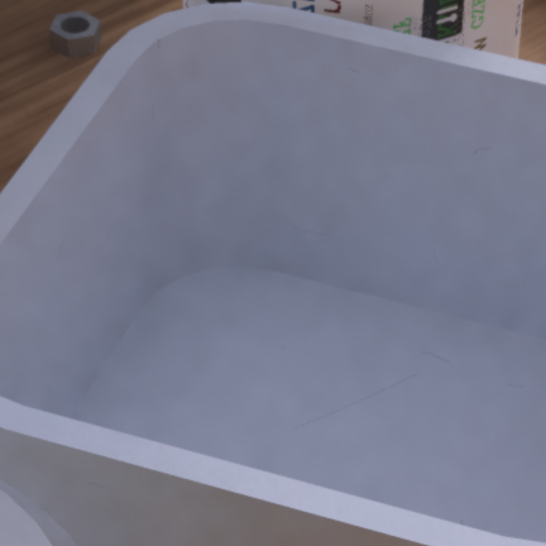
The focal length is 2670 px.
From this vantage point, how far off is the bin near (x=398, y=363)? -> 48.8 cm
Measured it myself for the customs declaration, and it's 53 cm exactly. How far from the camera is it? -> 53 cm
